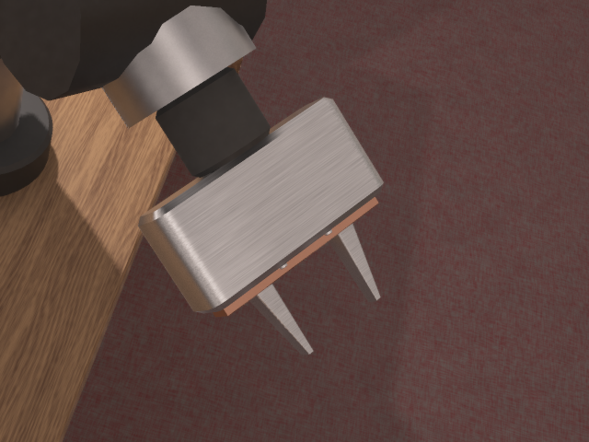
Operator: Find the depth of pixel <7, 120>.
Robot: approx. 37.1 inches
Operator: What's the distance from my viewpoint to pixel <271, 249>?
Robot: approx. 24.2 inches
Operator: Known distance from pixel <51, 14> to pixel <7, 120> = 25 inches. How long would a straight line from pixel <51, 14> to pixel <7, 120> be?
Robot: 25 inches
